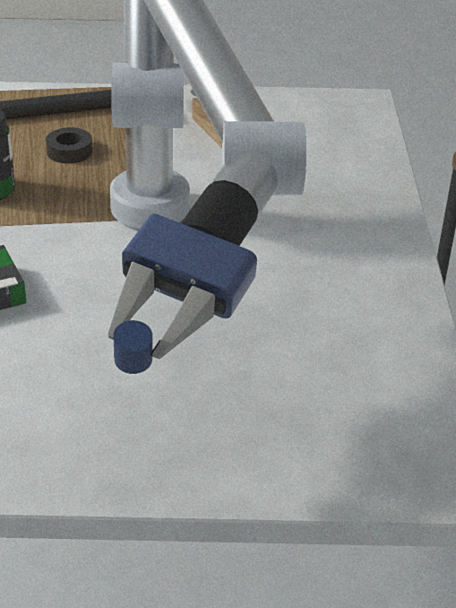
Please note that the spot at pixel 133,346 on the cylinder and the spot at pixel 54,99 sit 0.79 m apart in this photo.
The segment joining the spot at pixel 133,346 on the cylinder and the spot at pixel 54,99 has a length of 0.79 m.
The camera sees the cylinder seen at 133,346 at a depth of 1.054 m.
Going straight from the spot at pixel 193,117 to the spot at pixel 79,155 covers 0.218 m.
